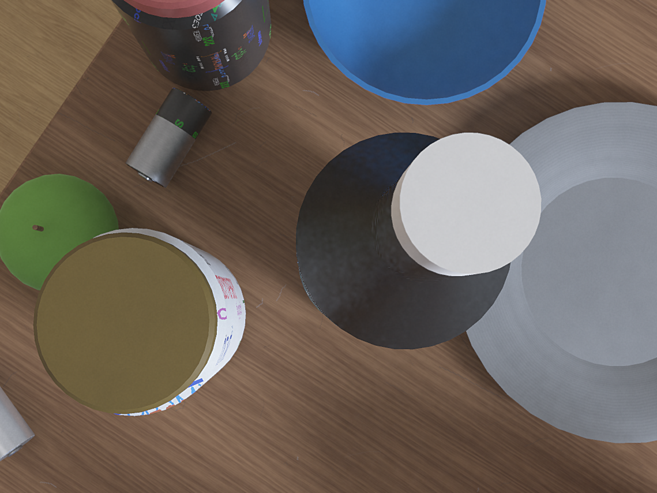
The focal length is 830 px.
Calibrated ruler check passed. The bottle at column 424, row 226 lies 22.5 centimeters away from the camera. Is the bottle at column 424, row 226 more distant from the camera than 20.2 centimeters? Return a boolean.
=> true
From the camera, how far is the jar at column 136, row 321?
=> 42.3 centimeters
